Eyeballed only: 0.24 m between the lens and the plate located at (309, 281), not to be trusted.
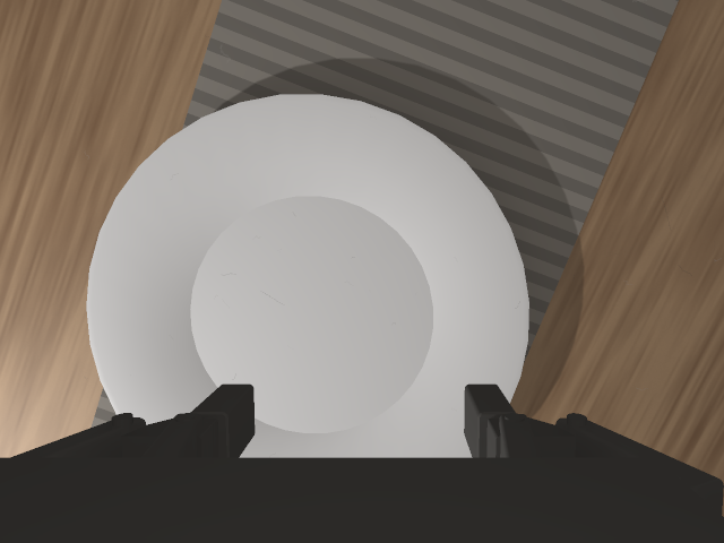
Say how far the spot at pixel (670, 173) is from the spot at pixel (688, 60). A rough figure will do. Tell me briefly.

I'd say 0.06 m.

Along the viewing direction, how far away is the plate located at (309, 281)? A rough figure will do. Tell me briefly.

That's 0.27 m.

